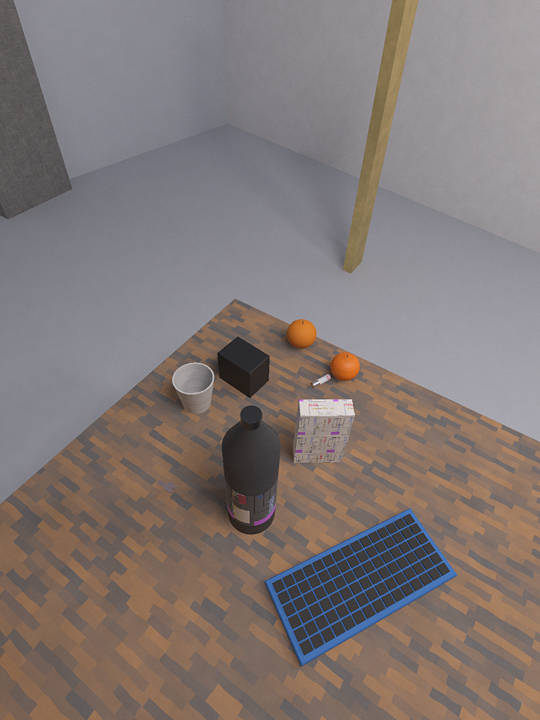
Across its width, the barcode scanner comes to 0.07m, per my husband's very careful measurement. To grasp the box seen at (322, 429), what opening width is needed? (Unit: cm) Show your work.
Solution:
Depth: about 81.9 cm
Opposite edges: (294, 431), (350, 431)
Span in pixels = 350 - 294 = 56 px
Focal length: about 450 px
Physical span = depth * span in pixels / focal length = 81.9 * 56 / 450 = 10.2 cm
